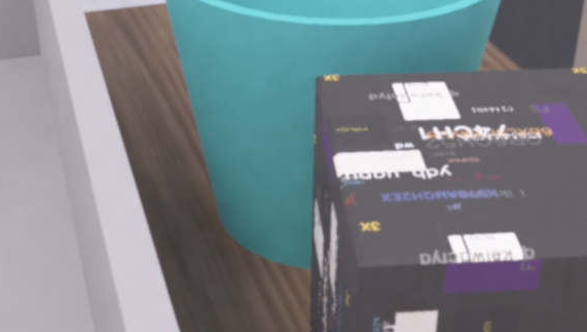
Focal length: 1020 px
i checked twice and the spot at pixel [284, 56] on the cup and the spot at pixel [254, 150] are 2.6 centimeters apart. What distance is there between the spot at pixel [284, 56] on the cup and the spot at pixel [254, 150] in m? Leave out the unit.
0.026
